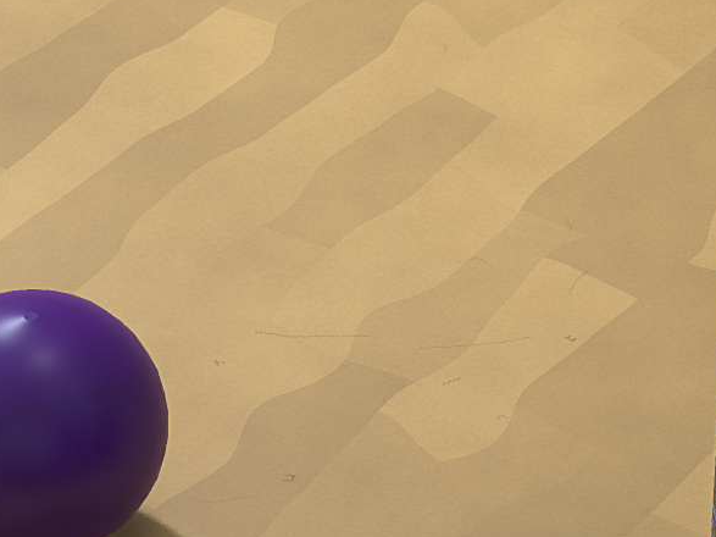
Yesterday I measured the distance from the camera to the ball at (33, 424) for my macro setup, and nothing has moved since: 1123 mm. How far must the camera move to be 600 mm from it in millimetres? 523 mm
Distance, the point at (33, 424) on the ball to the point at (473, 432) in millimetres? 101 mm
